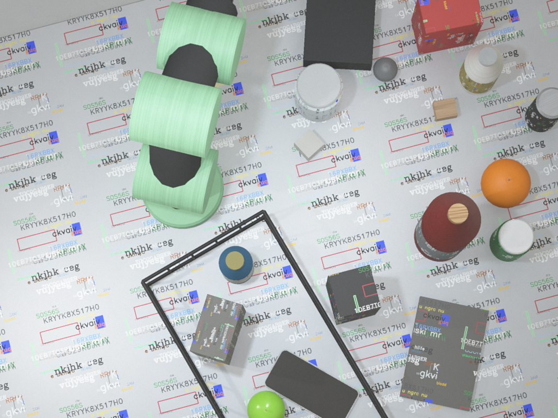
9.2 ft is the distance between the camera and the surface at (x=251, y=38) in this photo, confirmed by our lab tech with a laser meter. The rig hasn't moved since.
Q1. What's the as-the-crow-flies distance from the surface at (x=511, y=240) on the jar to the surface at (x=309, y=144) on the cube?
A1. Straight line: 1.3 ft.

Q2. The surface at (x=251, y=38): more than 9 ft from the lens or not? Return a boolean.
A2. True

